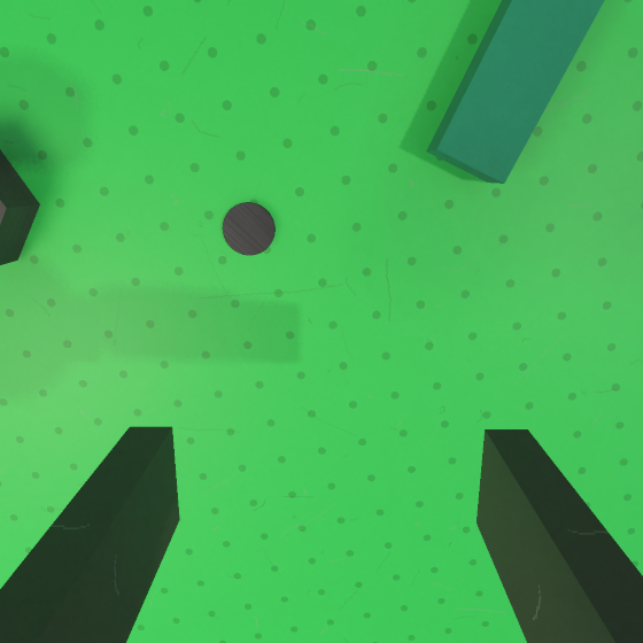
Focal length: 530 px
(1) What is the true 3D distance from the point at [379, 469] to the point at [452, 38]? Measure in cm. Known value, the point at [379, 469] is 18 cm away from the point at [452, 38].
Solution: 18 cm.
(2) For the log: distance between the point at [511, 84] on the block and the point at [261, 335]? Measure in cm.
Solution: 13 cm.
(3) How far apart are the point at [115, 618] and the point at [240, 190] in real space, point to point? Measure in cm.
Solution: 16 cm.
